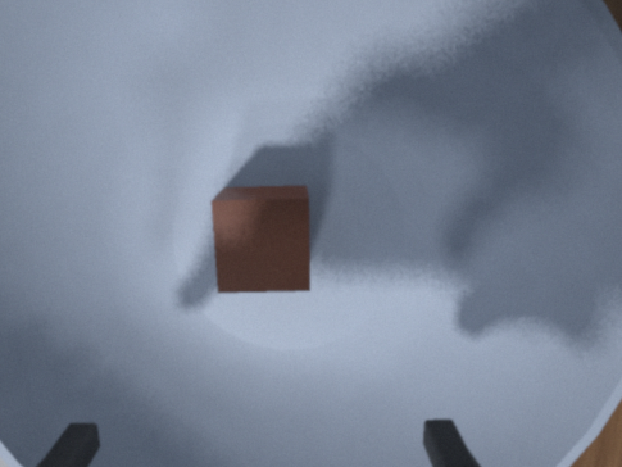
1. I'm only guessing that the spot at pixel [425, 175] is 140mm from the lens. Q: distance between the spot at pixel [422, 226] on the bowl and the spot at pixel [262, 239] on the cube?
56mm
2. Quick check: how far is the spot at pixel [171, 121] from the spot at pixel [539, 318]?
123mm
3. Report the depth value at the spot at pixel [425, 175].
156mm
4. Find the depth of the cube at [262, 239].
134mm
